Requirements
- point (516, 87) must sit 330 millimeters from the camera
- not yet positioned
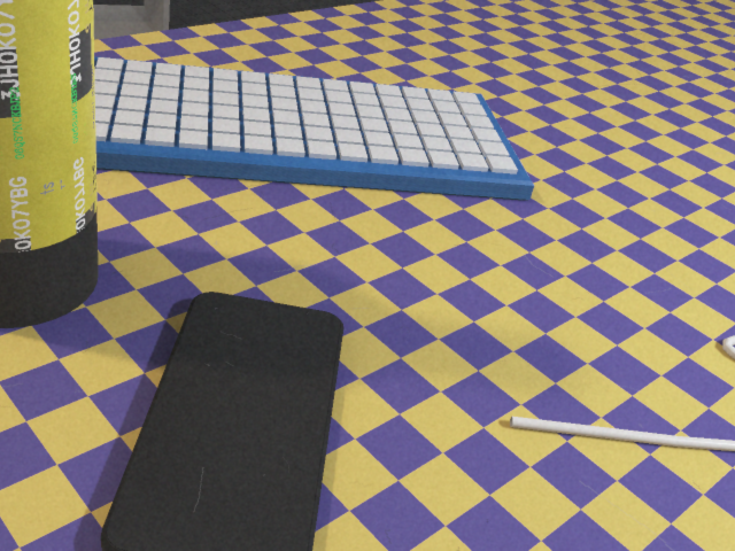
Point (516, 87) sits 682 millimeters from the camera.
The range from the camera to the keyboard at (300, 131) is 520 millimeters.
